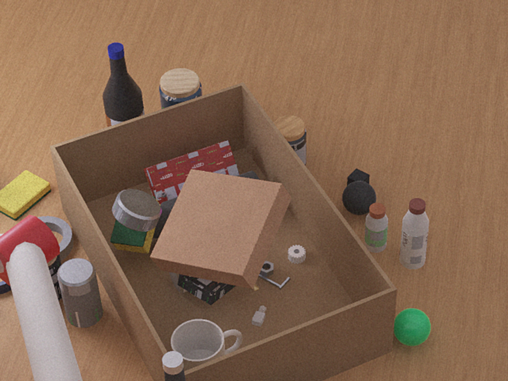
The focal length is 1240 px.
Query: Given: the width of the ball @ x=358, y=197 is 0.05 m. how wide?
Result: 0.05 m
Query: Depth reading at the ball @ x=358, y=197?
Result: 1.88 m
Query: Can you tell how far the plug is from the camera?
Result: 1.76 m
